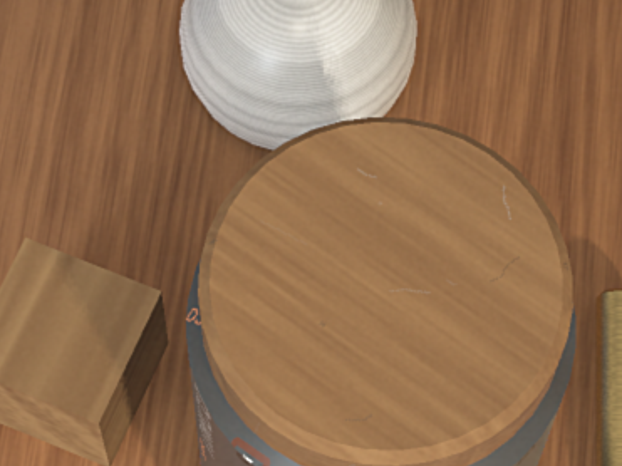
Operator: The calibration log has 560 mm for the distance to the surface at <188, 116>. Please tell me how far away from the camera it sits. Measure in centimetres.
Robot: 56
